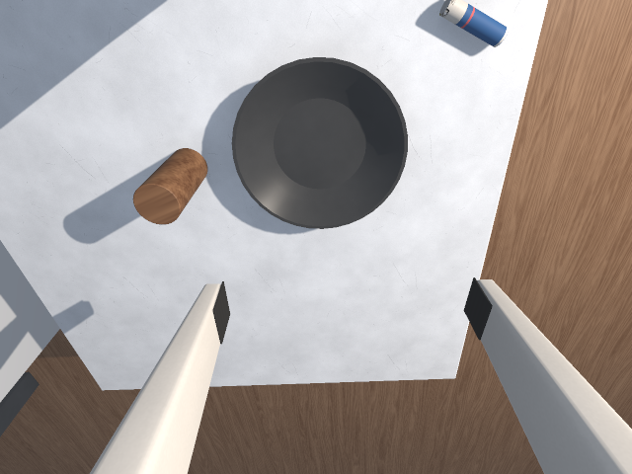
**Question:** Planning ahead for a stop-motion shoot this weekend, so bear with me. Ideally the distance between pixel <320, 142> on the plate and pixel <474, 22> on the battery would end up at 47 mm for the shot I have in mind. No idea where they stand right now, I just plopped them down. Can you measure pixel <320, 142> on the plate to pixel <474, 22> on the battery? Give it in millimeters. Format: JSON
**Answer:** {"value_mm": 143}

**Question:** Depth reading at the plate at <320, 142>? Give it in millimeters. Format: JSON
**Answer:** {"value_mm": 309}

